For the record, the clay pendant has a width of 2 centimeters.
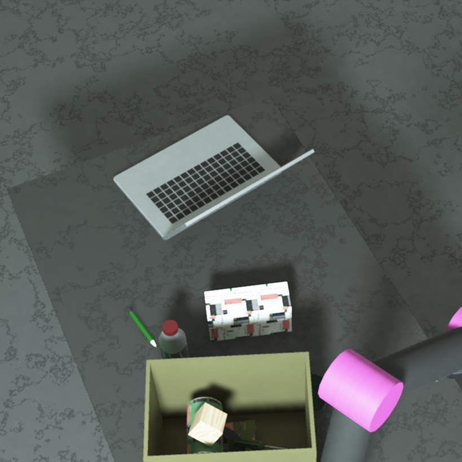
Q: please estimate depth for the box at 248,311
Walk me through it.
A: Real size ≈ 10.9 cm
Endpoints: (246, 287), (252, 336)
Size in the image = sqrt((252 - 246)^2 + (336 - 287)^2) = 49 px
Focal length ≈ 1080 px
Distance = focal length * real size / size in the image = 1080 * 10.9 / 49 = 240.2 cm
